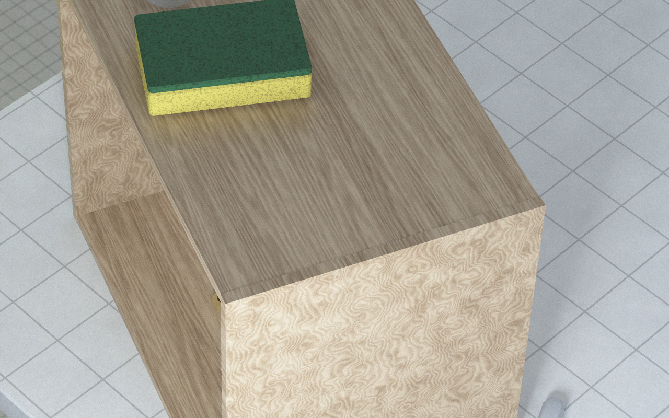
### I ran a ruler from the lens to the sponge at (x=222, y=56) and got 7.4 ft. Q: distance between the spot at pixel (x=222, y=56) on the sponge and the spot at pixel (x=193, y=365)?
roughly 1.3 ft

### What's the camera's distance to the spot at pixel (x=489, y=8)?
roughly 9.5 ft

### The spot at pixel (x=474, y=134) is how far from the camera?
roughly 7.4 ft

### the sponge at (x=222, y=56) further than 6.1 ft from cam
yes

